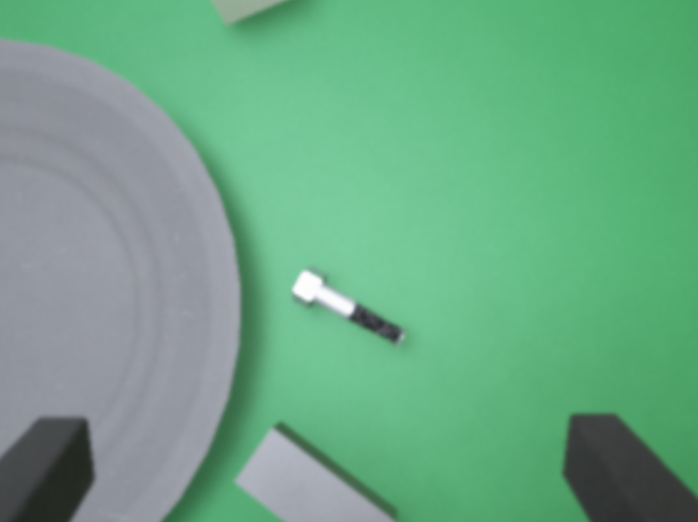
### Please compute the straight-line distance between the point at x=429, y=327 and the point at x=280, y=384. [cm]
5.6cm.

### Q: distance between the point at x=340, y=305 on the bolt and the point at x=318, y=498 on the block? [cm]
6.2cm.

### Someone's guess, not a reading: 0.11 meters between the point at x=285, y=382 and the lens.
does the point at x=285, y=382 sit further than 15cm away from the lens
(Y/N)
Y.

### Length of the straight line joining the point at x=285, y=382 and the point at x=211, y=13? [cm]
14.5cm.

